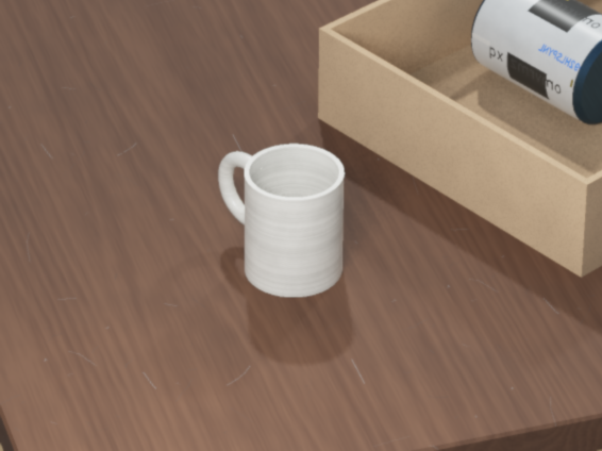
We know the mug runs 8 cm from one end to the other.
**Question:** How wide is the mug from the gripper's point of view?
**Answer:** 5 cm

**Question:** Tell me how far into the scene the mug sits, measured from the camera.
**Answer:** 185 cm

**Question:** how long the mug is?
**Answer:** 8 cm

